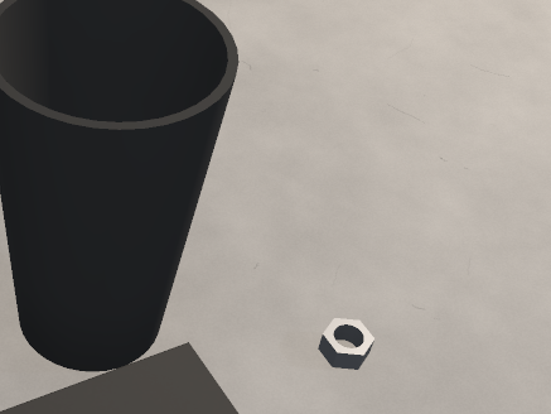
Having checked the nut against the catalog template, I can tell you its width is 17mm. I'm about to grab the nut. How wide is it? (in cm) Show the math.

Actual size: about 1.7 cm, as given
Answer: 1.7 cm
